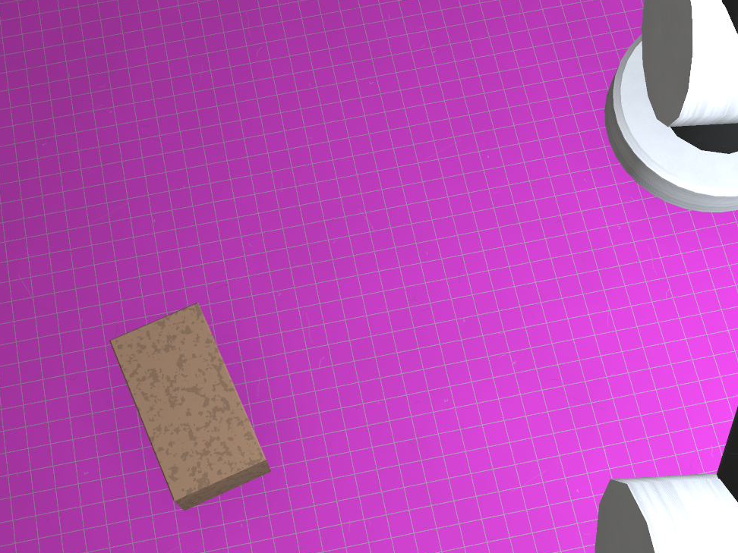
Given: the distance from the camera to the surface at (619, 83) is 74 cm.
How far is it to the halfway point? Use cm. That would be 37 centimetres.
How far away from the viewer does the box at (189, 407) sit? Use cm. Depth: 66 centimetres.
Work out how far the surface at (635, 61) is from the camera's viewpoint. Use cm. 74.4 centimetres.
